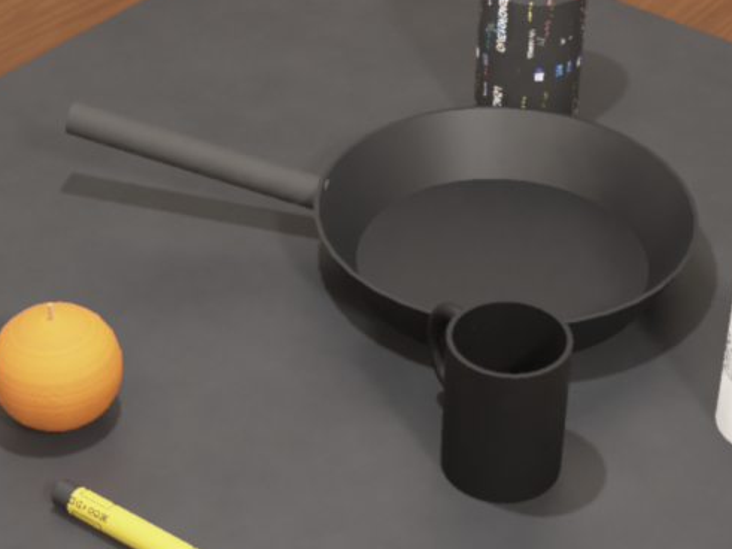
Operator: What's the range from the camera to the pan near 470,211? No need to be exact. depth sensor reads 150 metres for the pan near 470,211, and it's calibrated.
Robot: I think there's been a mix-up: it looks like 1.26 metres, not 150 metres.
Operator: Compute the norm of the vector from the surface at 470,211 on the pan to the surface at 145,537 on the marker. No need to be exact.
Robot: Approximately 0.36 metres.
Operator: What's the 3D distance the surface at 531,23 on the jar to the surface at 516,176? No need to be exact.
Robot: Approximately 0.1 metres.
